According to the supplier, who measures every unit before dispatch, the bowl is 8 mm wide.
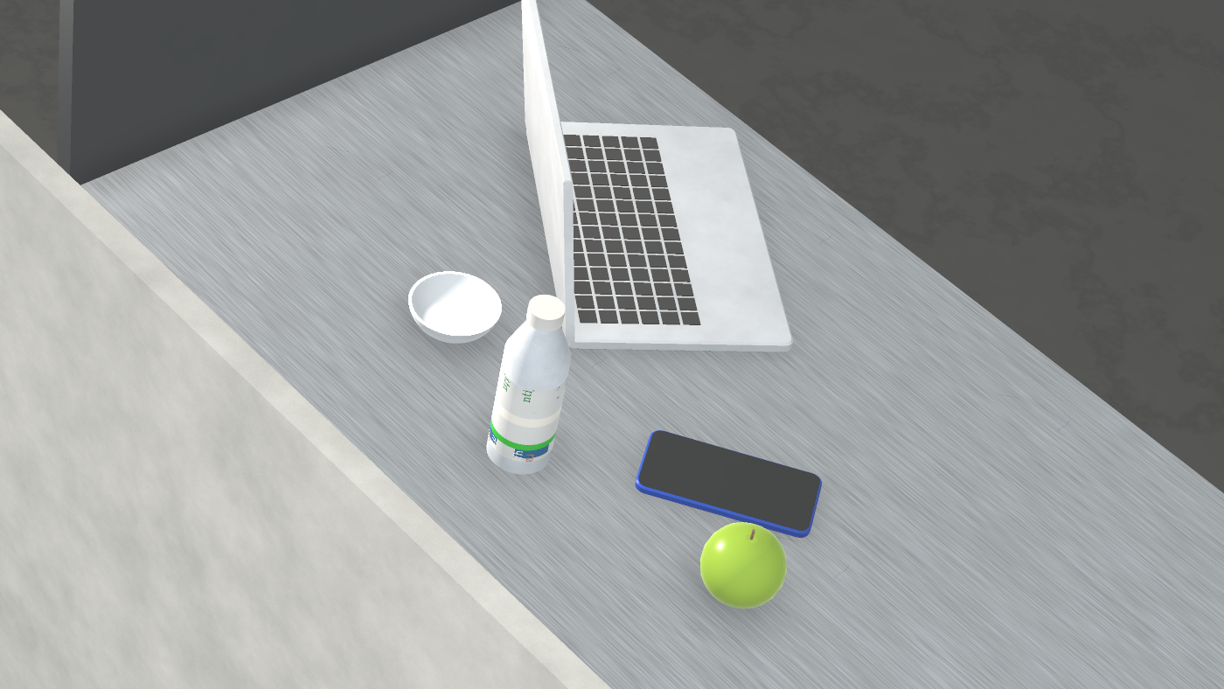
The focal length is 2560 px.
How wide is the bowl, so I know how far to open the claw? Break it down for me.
8 mm can't be right, so I'll go by the picture.
Depth ≈ 226.5 cm
Endpoints: (409, 307), (501, 307)
Size in the image = 501 - 409 = 92 px
Physical size = depth * size in the image / focal length = 226.5 * 92 / 2560 = 8.1 cm
